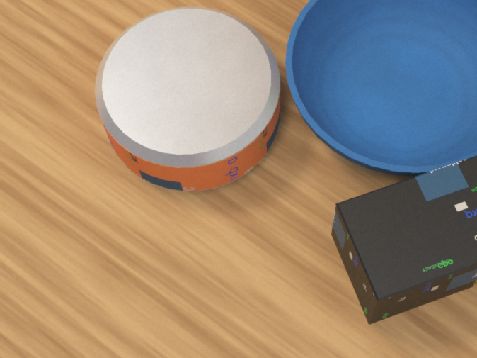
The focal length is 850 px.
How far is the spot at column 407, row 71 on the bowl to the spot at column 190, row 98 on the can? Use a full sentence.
A straight line from the spot at column 407, row 71 on the bowl to the spot at column 190, row 98 on the can would be 4.5 inches long.
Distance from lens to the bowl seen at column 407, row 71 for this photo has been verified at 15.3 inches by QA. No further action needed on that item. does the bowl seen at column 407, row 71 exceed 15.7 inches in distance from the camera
No.
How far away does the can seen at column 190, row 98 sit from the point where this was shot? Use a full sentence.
Measured from the camera, the can seen at column 190, row 98 is 13.8 inches away.
